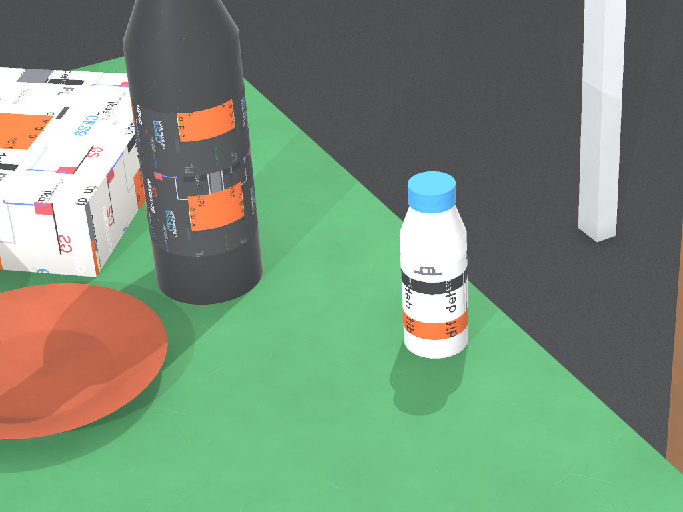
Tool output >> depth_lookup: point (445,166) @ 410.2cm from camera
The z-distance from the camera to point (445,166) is 410.2cm.
